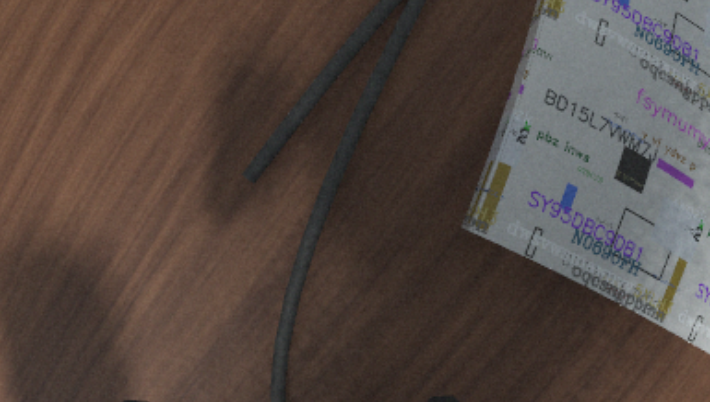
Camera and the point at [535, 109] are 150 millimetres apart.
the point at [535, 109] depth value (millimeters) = 150
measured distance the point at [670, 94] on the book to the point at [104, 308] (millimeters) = 213
